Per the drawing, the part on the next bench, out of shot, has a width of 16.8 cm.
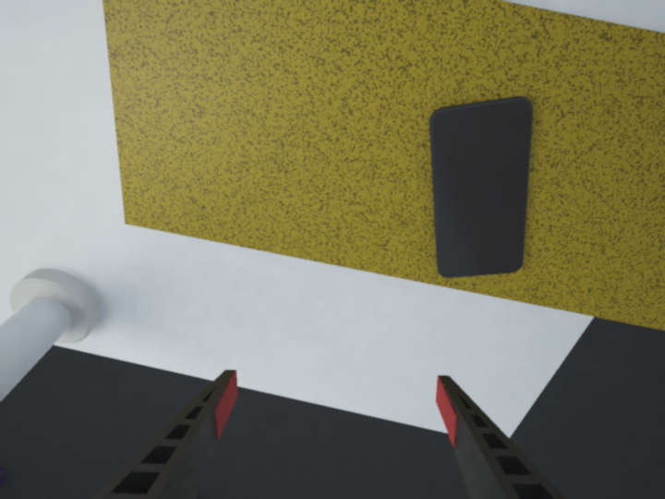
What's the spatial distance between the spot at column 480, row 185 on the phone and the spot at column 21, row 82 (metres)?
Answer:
0.391
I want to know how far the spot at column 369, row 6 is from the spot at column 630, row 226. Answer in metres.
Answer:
0.281
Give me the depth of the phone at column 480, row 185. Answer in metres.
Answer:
0.351
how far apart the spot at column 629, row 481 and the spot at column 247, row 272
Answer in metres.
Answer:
1.715
